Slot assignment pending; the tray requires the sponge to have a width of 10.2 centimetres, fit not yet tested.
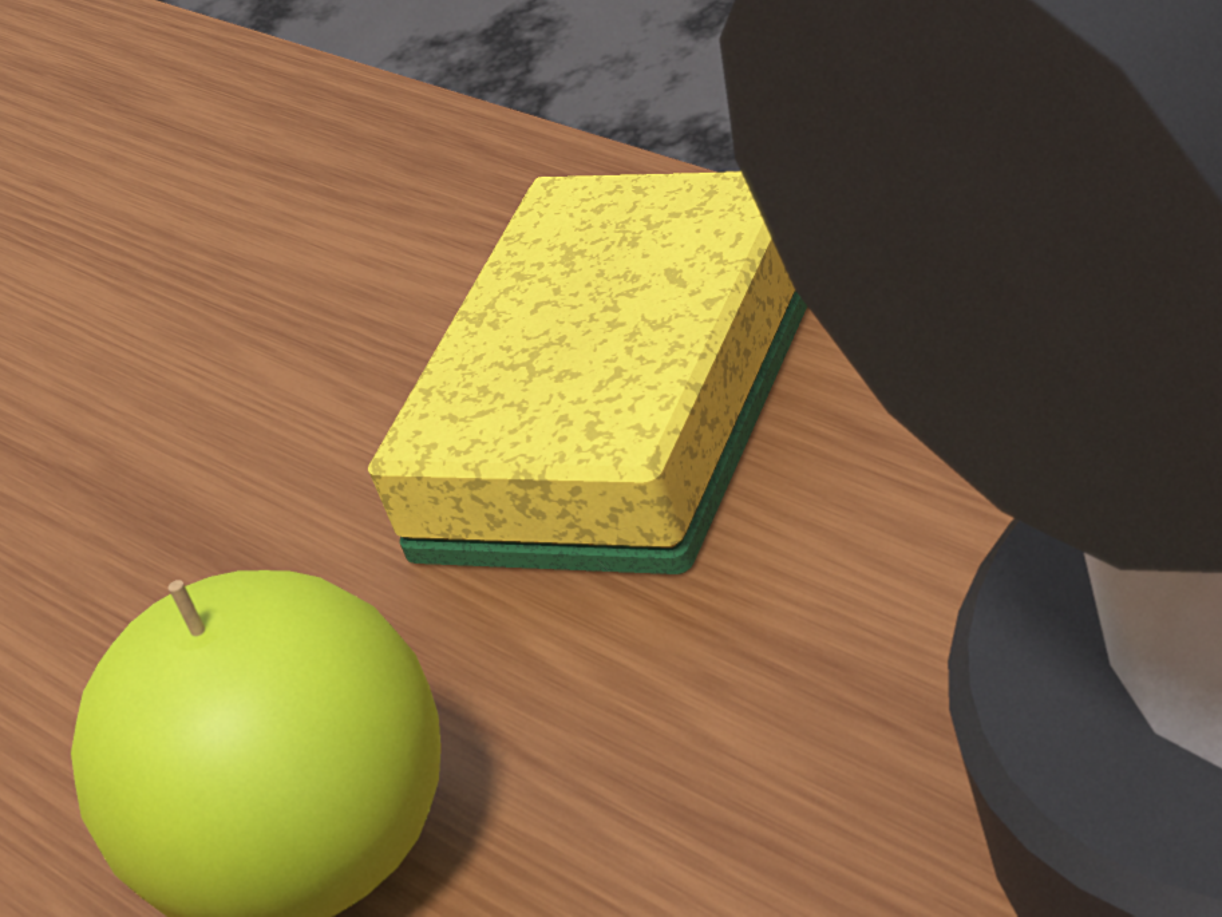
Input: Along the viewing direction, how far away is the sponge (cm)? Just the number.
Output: 52.4
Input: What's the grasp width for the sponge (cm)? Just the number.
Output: 6.4
